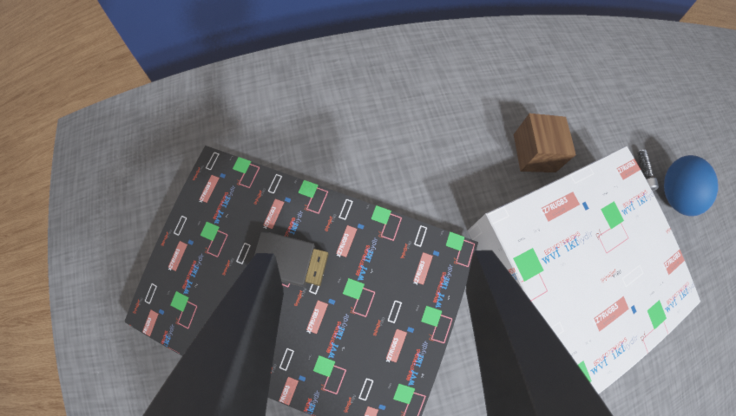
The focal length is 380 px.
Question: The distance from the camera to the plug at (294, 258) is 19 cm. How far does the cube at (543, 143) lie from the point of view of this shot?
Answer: Approx. 21.3 cm.

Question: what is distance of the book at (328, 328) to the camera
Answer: Approx. 18.9 cm.

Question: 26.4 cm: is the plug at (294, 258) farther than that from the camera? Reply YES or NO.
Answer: NO.

